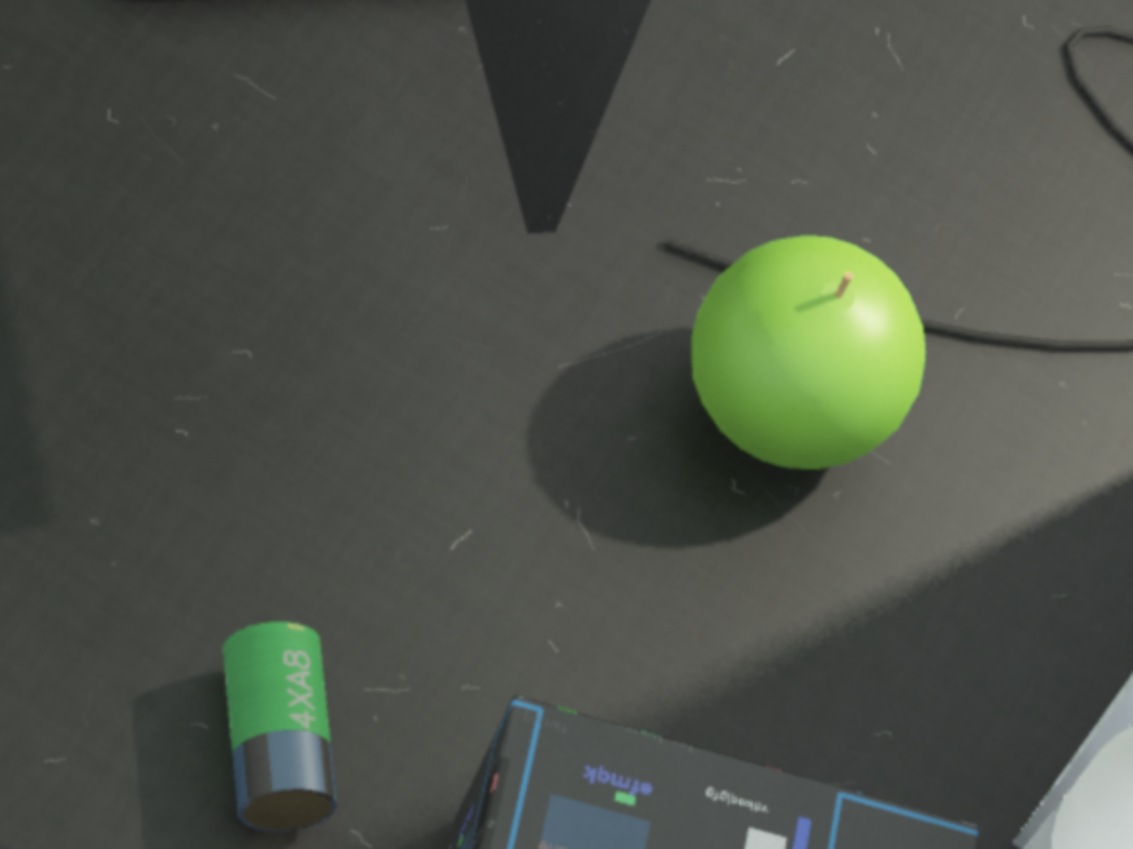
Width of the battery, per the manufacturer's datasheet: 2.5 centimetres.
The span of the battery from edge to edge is 2.5 centimetres.
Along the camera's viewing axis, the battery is 102.8 centimetres out.
